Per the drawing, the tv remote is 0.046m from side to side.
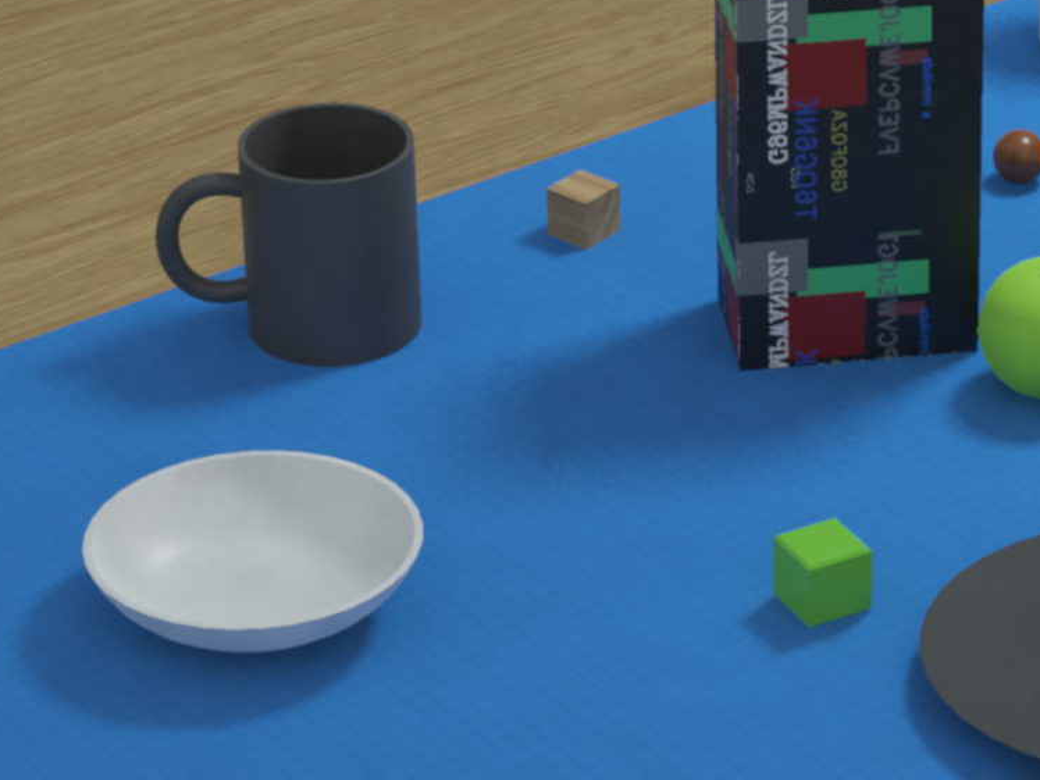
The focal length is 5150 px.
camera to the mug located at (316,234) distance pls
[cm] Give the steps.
Physical size: about 11.0 cm
Edge pixels: (156, 242), (417, 231)
Apparent size = sqrt((417 - 156)^2 + (242 - 231)^2) = 261 px
Distance from the camera = focal length * physical size / apparent size = 5150 * 11.0 / 261 = 217.0 cm
